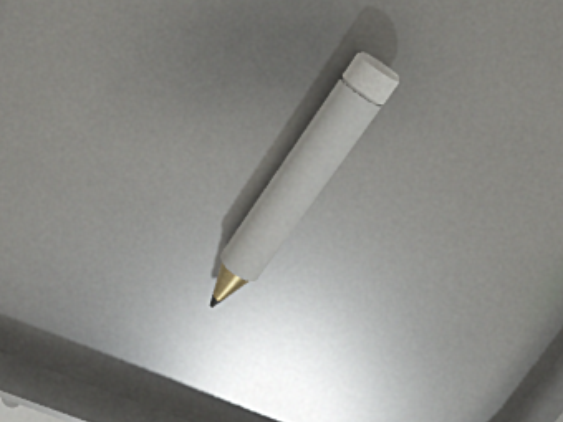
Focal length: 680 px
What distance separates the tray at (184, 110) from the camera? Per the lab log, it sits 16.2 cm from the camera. 16.2 cm.
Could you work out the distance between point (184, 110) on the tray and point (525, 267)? About 9.7 cm.
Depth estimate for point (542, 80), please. About 16 cm.
